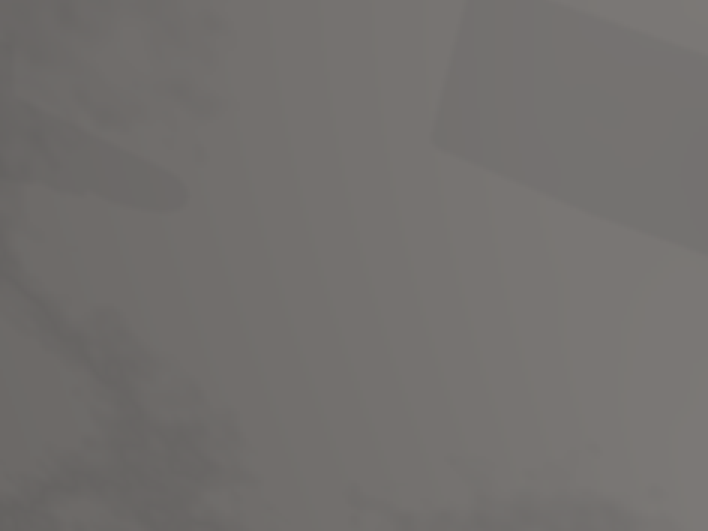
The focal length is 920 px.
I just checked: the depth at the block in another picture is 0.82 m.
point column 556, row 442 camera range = 0.168 m
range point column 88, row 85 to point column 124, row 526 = 0.118 m
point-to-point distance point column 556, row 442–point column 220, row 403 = 0.076 m
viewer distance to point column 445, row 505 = 0.188 m
